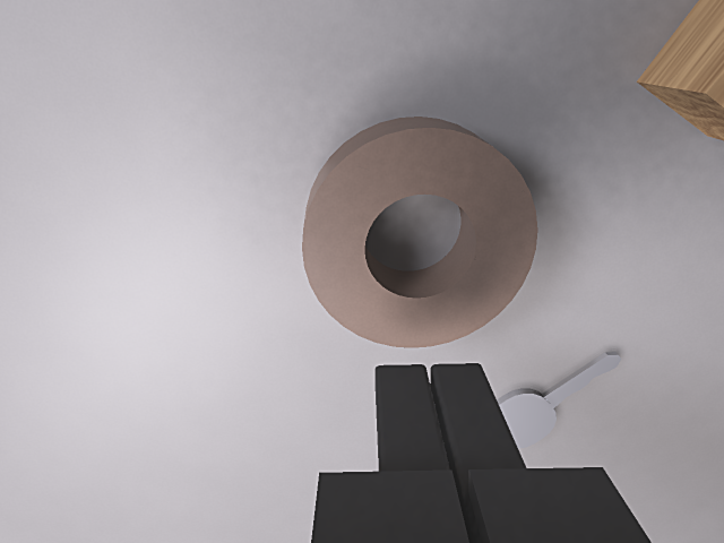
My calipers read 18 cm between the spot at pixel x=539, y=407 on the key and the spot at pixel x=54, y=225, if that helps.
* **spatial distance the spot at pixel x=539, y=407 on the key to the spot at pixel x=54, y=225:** 18 cm
